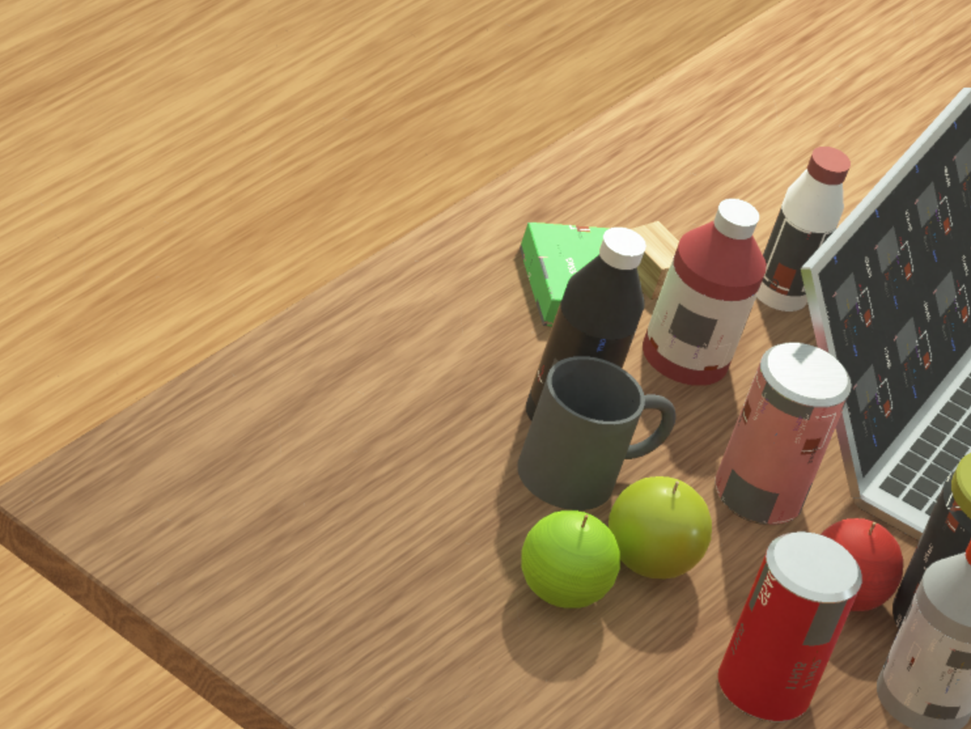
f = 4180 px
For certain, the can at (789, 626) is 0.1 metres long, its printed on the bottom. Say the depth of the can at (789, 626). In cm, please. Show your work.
Real size: about 10.0 cm (from the question)
Edge pixels: (751, 716), (826, 538)
Size in pixels = sqrt((826 - 751)^2 + (716 - 538)^2) = 193 px
Distance = focal length * real size / size in pixels = 4180 * 10.0 / 193 = 216.6 cm
